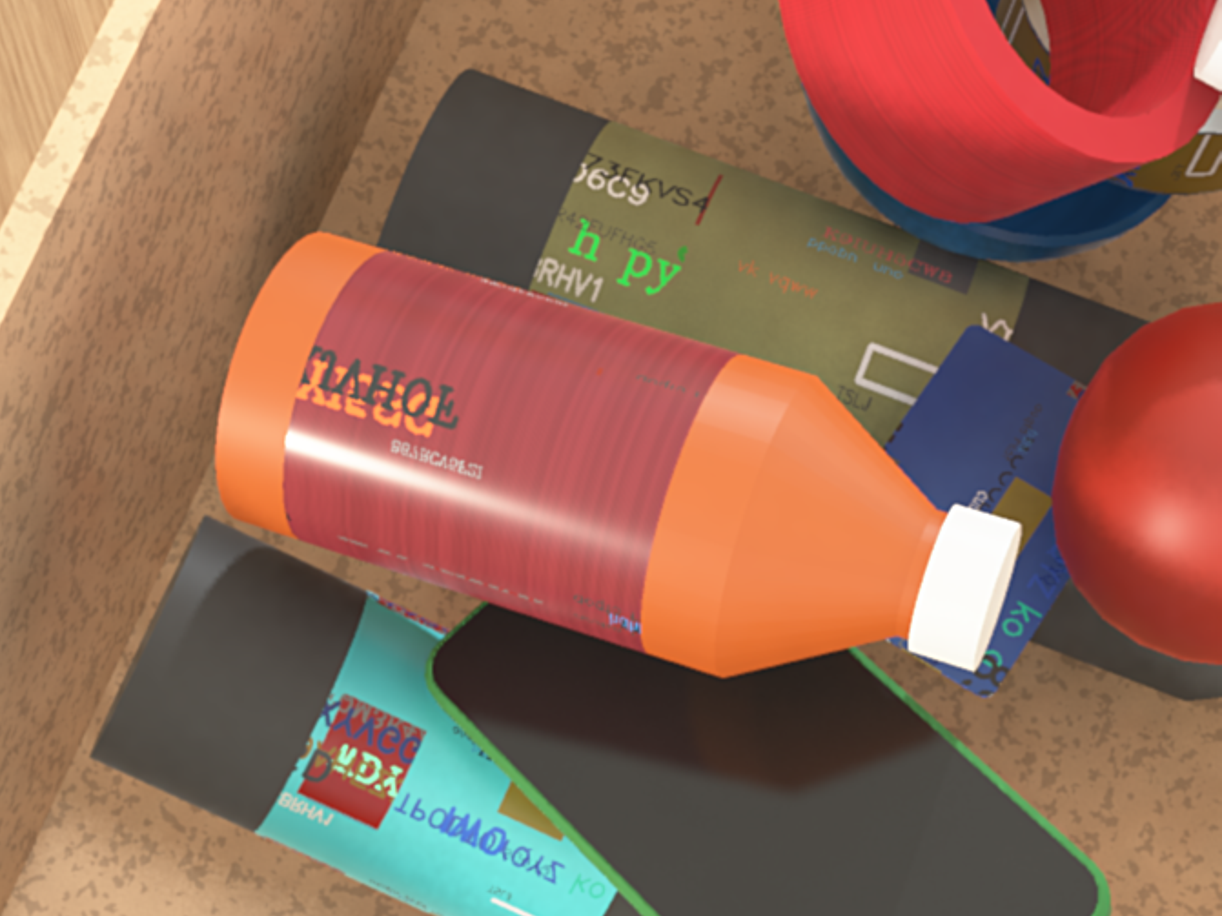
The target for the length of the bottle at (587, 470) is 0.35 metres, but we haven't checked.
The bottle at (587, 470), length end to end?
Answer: 0.158 metres
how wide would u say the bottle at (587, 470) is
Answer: 0.061 metres
